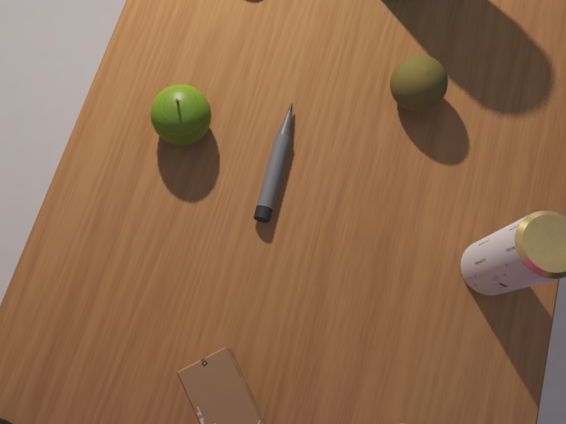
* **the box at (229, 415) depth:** 40.7 cm
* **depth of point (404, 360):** 57.9 cm
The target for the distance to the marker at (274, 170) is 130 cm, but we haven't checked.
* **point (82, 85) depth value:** 136.9 cm
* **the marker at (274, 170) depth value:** 59.7 cm
